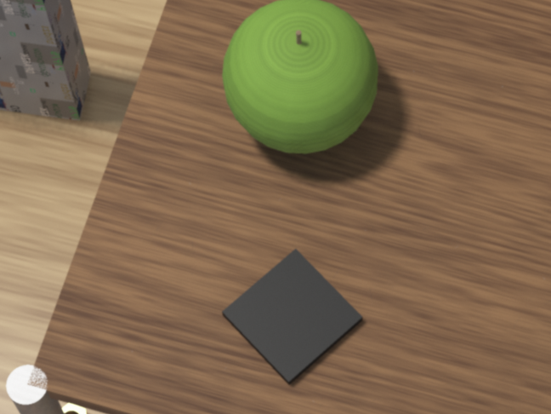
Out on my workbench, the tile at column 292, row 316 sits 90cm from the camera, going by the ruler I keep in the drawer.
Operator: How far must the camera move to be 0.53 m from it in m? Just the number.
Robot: 0.37
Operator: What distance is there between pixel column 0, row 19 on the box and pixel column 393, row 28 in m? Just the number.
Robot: 0.272
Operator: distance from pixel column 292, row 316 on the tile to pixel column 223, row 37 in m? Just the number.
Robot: 0.161
